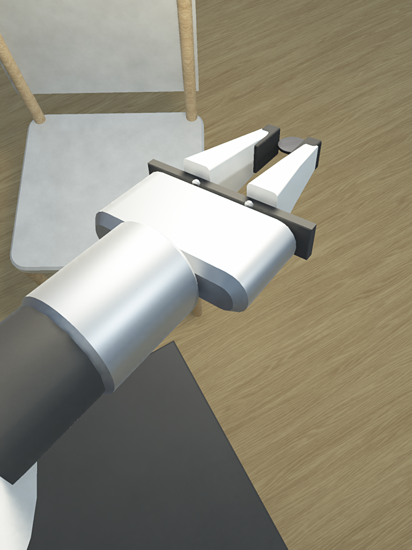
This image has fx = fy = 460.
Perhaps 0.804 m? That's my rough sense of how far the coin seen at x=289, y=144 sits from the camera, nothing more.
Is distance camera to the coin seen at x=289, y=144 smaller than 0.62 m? yes
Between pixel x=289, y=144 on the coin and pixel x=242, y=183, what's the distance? About 0.04 m.
